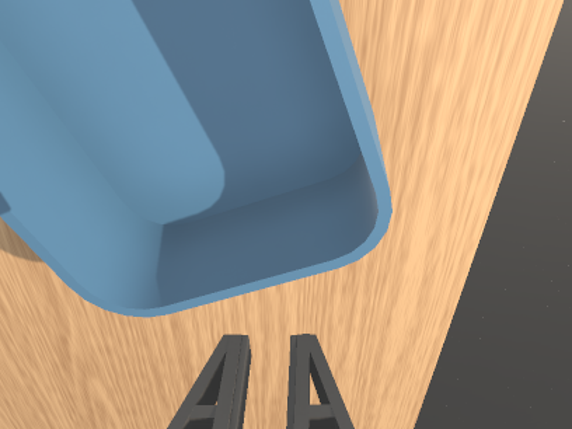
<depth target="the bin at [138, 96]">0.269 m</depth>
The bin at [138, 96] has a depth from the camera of 0.269 m.
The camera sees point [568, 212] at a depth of 1.243 m.
